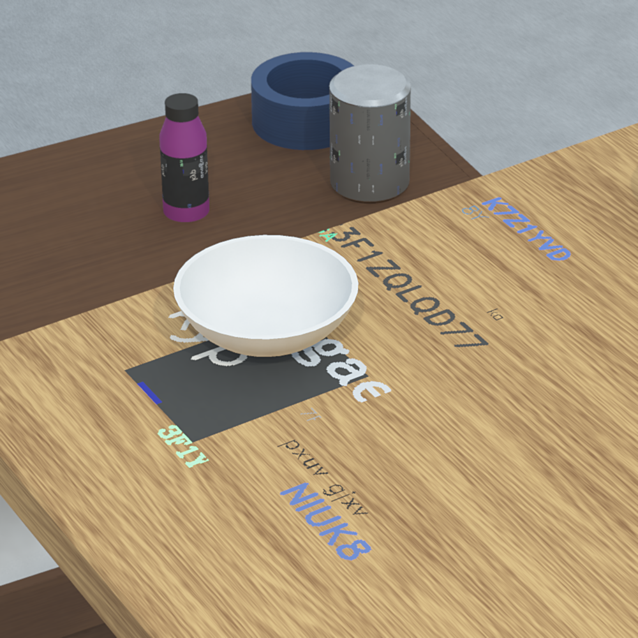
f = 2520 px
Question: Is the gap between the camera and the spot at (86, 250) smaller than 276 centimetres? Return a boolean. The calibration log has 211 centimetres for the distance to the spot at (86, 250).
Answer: True

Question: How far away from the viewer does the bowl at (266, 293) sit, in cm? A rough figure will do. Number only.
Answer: 118

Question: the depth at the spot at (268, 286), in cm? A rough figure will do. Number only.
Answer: 118

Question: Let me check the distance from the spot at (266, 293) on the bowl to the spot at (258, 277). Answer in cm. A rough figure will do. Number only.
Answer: 1

